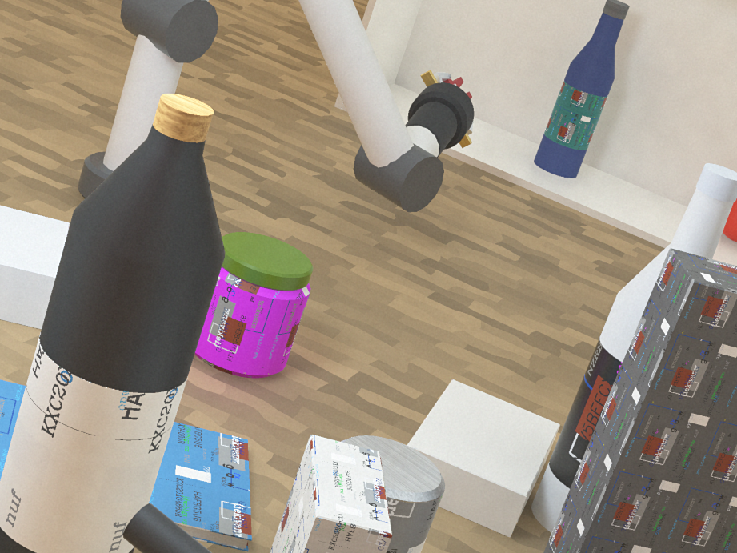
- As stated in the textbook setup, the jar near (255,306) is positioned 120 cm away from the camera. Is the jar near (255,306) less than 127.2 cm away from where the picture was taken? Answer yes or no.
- yes
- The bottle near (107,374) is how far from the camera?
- The camera is 83.4 cm from the bottle near (107,374).
